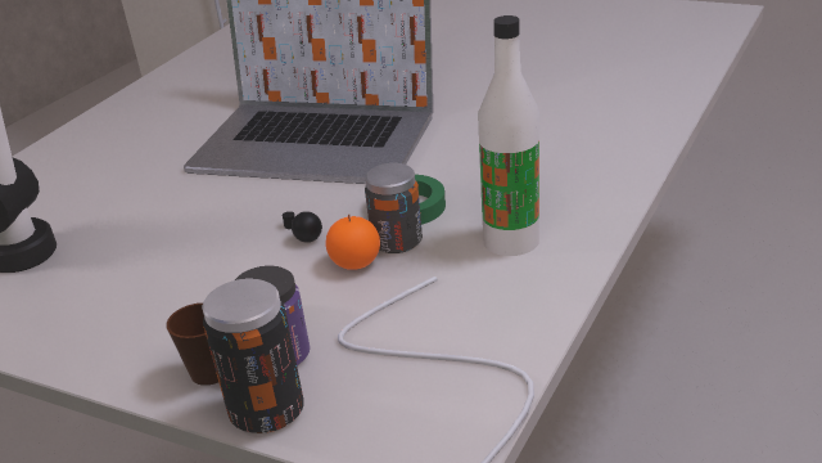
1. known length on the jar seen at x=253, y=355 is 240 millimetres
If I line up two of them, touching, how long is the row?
480 millimetres
